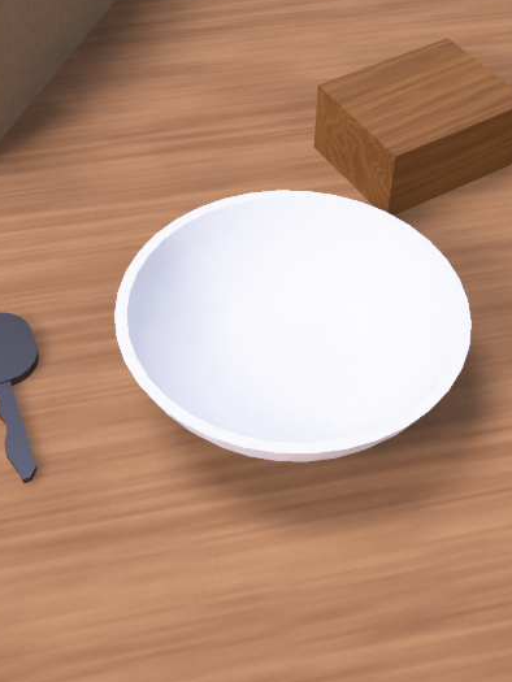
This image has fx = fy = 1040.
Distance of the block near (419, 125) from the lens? 32cm
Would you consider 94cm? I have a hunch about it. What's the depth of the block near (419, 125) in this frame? 32cm
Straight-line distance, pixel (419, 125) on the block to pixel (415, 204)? 3cm
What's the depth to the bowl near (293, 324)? 30cm
